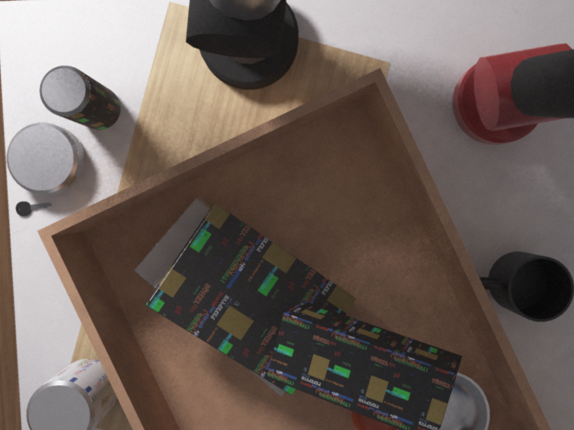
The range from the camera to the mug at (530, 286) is 82 cm.
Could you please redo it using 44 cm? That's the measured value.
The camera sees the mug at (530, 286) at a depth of 44 cm.
